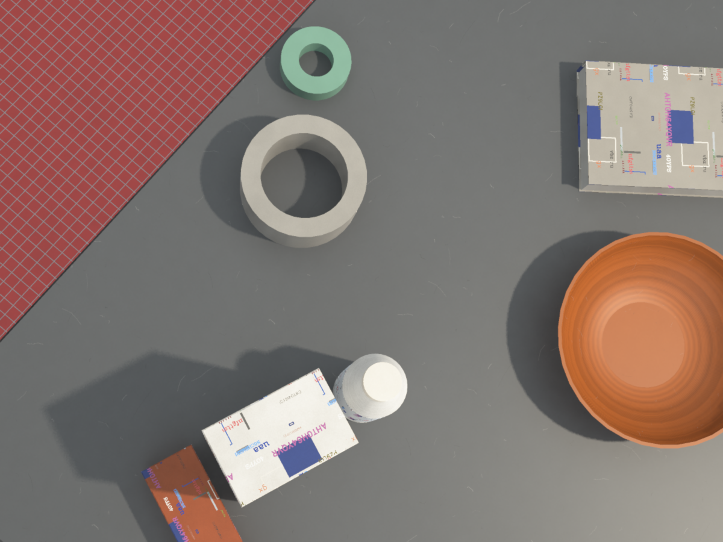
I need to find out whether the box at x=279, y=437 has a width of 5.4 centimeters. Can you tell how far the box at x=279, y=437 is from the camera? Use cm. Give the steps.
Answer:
Real size ≈ 6.1 cm
Opposite edges: (259, 400), (299, 474)
Apparent size = √((299 - 259)² + (474 - 400)²) = 84 px
Focal length ≈ 1130 px
Distance from the camera = focal length · real size / apparent size = 1130 · 6.1 / 84 = 82.1 cm
